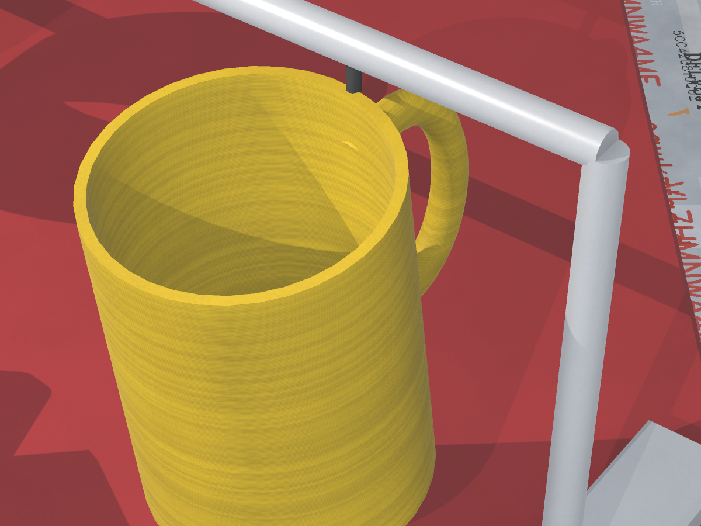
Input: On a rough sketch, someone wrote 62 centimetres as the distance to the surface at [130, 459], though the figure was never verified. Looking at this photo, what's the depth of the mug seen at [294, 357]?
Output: 52.8 centimetres
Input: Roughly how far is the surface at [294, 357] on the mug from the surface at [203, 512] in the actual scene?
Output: 6.8 centimetres
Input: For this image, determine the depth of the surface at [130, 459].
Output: 67.4 centimetres
